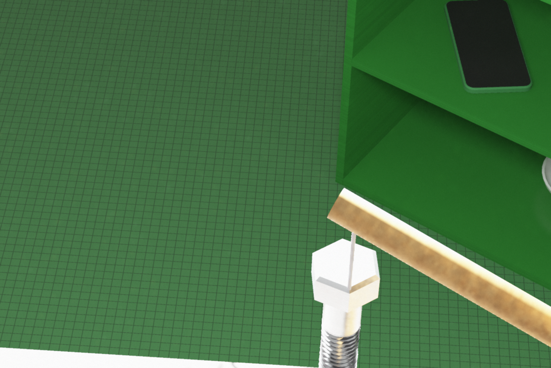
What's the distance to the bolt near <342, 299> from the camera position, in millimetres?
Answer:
566 mm.
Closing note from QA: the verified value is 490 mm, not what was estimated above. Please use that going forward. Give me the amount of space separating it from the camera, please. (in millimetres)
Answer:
490 mm.
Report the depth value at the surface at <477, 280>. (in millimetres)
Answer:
453 mm.
